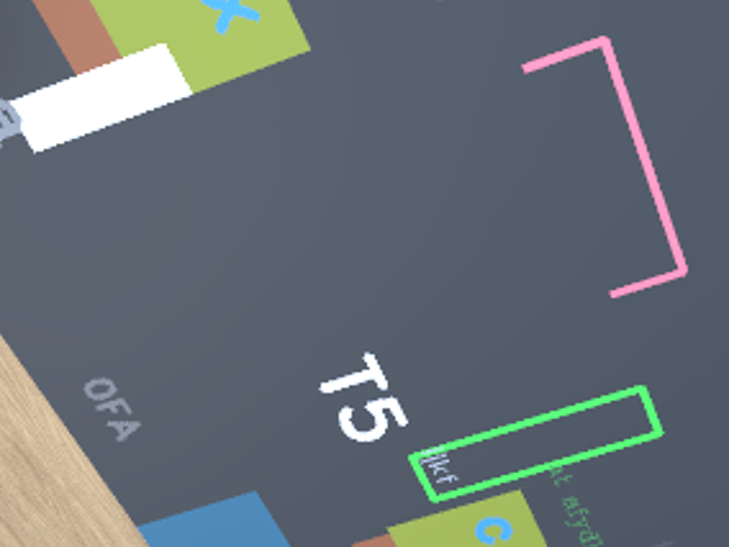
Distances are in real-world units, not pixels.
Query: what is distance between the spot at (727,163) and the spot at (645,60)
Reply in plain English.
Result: That's roughly 5.1 cm.
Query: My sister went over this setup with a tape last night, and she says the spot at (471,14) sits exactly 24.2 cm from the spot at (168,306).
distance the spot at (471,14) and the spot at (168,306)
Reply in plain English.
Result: Straight line: 24.2 cm.
